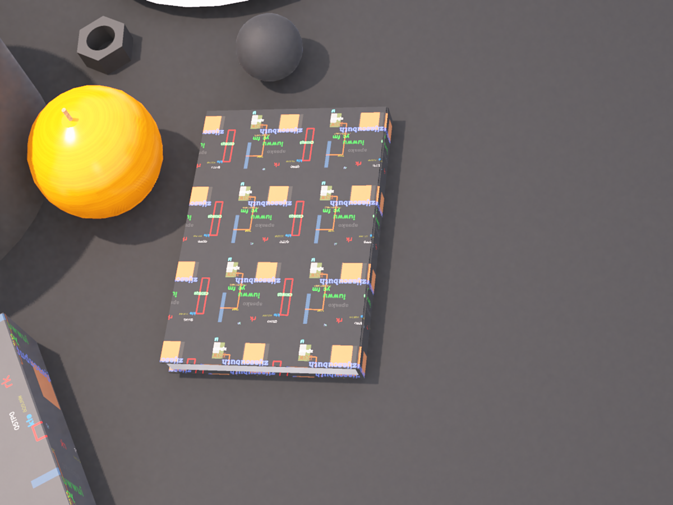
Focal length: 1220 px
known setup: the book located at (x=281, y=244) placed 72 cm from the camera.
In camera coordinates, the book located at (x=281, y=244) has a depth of 72 cm.
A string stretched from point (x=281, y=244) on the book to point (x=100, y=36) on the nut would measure 22.5 cm.
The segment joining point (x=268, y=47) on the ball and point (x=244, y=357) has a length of 20 cm.
